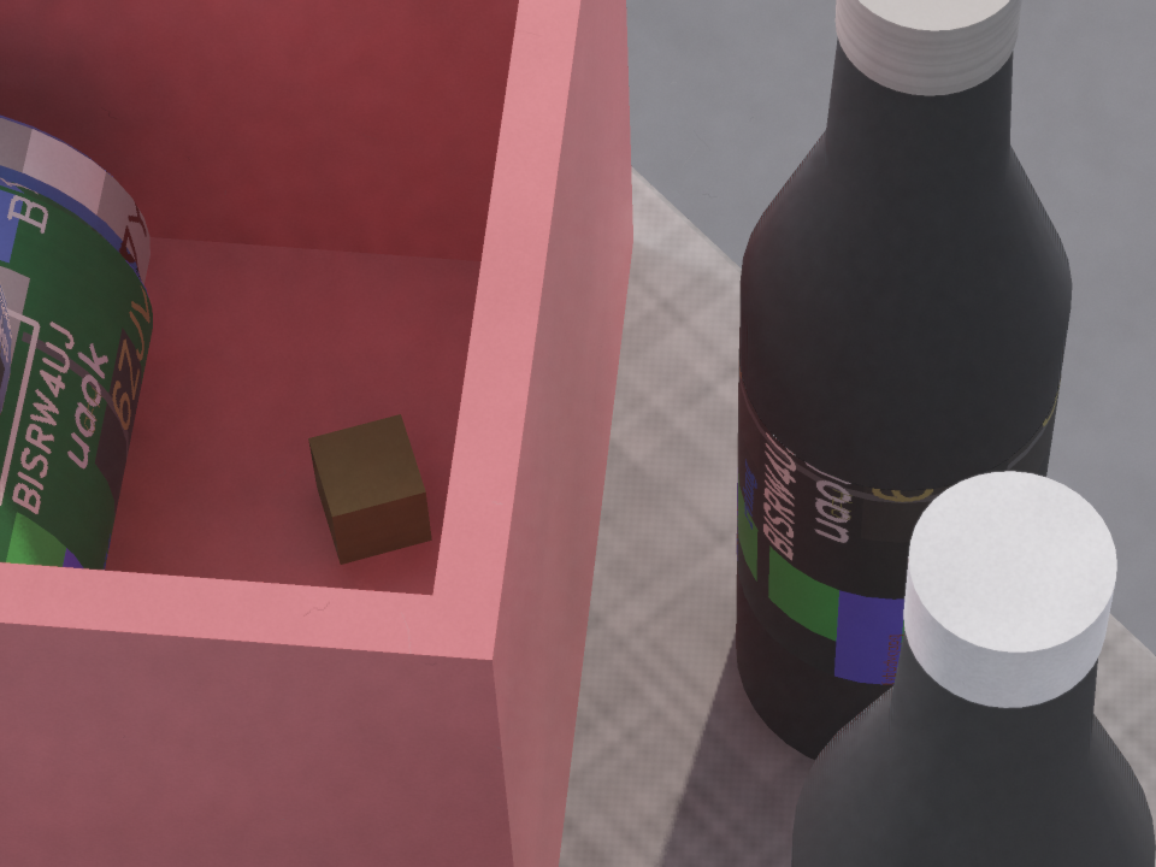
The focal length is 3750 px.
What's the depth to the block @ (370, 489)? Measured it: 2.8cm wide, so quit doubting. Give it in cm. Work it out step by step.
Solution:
Real size = 2.8 cm (as stated)
Edge pixels: (322, 502), (421, 475)
Size in the image = sqrt((421 - 322)^2 + (502 - 475)^2) = 103 px
Distance = focal length * real size / size in the image = 3750 * 2.8 / 103 = 101.9 cm
